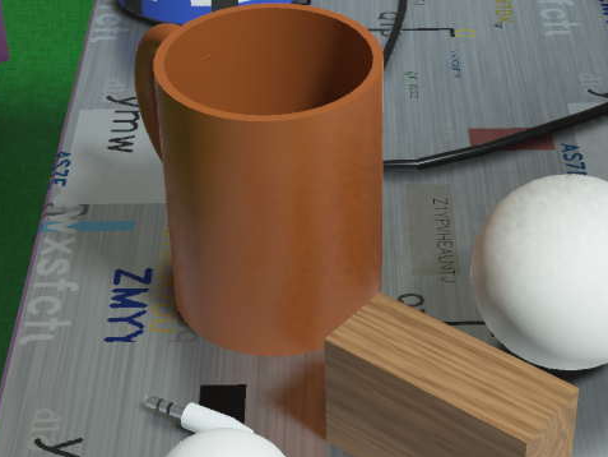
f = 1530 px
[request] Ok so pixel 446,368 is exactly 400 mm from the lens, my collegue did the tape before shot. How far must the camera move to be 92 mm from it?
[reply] It works out to 308 mm.
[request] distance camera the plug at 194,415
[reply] It's 433 mm away.
